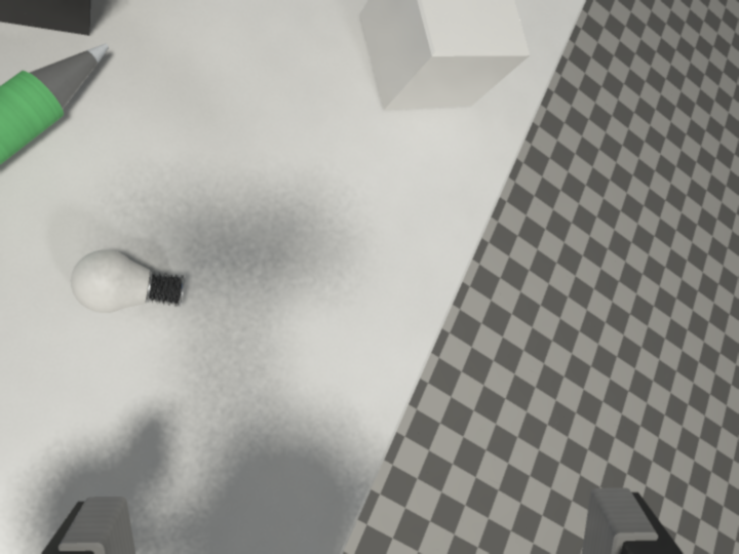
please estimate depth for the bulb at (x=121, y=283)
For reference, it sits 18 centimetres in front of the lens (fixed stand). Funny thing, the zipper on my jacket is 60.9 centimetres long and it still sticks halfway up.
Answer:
18 centimetres
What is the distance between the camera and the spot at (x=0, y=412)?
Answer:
17.7 centimetres
